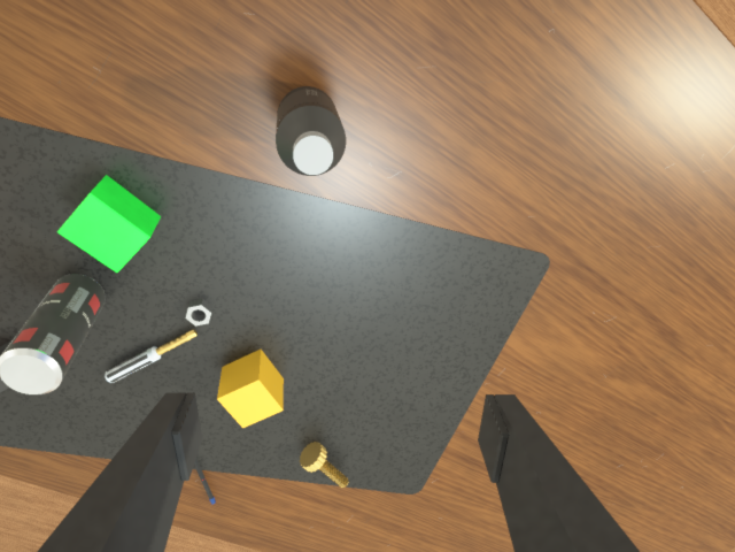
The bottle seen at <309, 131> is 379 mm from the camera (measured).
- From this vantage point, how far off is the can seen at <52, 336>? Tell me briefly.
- The camera is 436 mm from the can seen at <52, 336>.
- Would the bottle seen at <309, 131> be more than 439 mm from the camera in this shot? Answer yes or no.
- no
